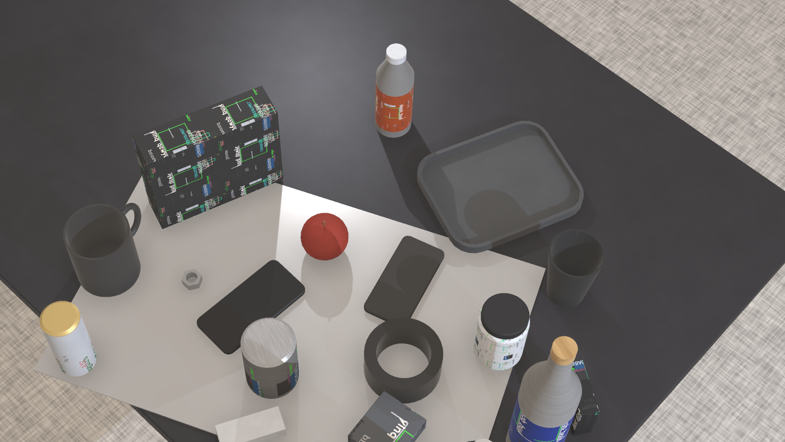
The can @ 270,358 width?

0.07m

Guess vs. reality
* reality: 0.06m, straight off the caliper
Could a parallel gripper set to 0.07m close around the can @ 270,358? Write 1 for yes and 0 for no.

1

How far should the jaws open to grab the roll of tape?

0.09m

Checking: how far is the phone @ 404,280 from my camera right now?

1.54m

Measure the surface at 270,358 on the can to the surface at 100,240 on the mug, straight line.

0.31m

